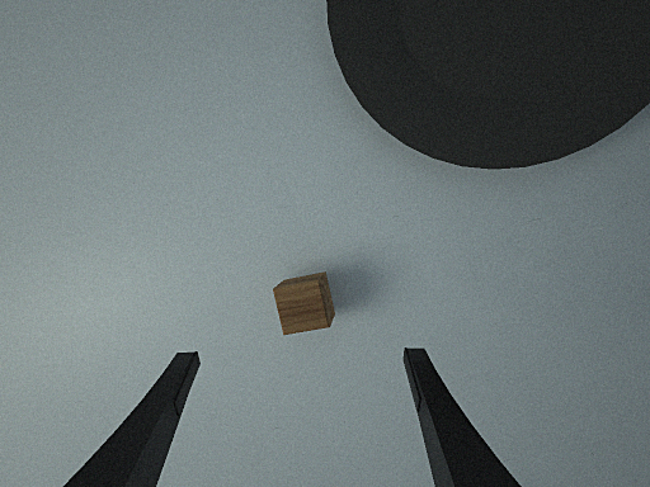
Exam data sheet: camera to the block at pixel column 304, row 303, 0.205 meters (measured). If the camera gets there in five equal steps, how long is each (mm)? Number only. 41
